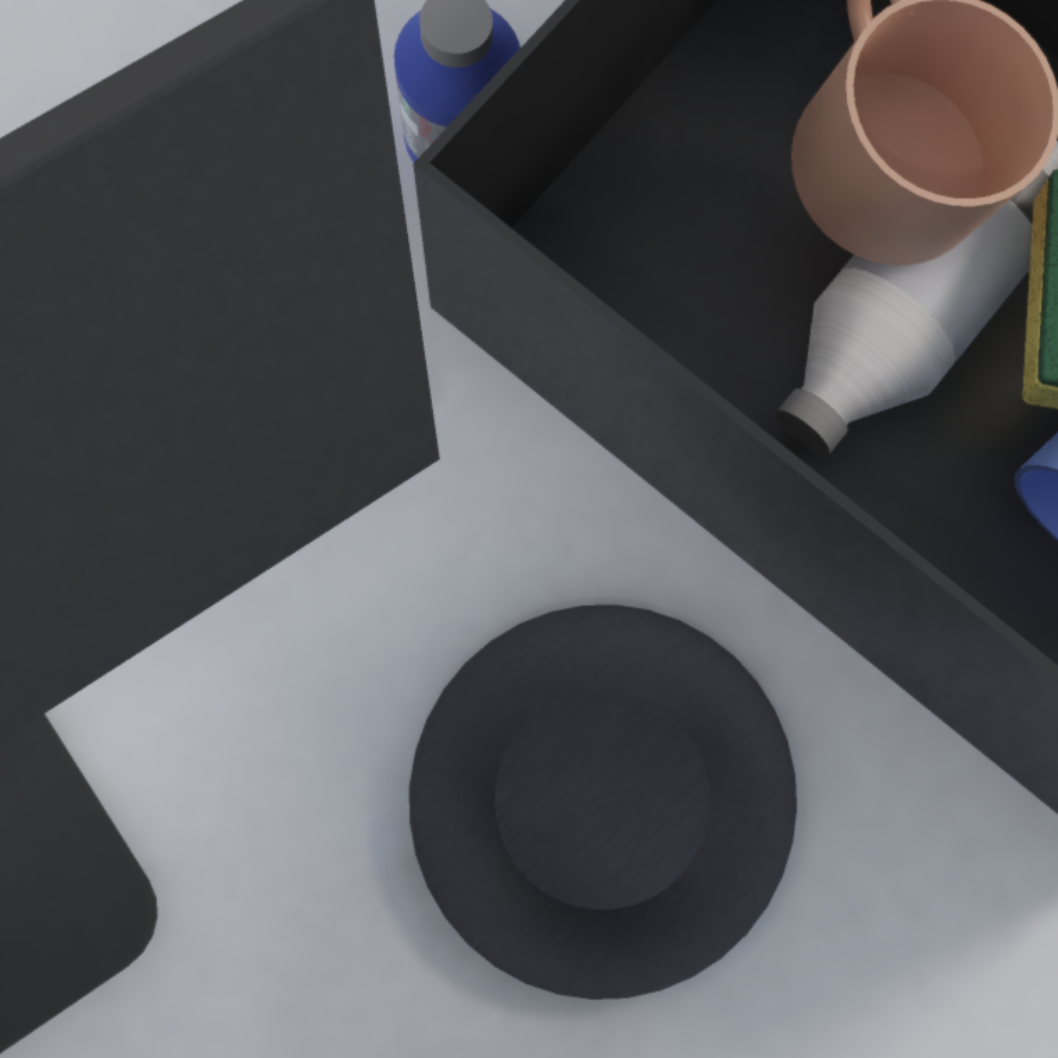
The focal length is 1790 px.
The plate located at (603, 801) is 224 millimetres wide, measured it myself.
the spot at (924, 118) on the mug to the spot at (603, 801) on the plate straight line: 446 millimetres.
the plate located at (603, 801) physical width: 224 millimetres.
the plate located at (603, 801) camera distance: 1050 millimetres.
